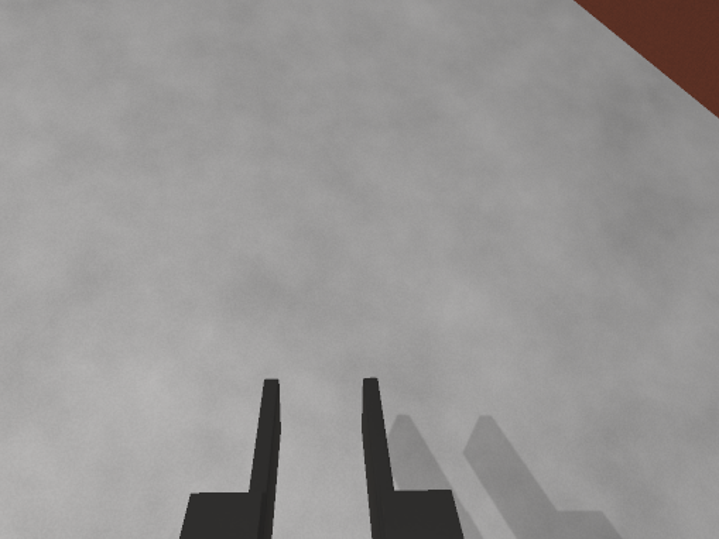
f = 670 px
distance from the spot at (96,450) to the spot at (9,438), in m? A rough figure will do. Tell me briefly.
About 0.03 m.
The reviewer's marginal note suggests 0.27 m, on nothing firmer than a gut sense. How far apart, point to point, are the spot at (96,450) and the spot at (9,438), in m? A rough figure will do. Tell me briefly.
About 0.03 m, straight-line.
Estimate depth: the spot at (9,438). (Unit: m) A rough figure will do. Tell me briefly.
Depth: 0.23 m.
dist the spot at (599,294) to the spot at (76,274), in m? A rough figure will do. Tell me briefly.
About 0.22 m.
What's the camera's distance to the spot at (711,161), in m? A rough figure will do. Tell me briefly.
Its depth is about 0.34 m.
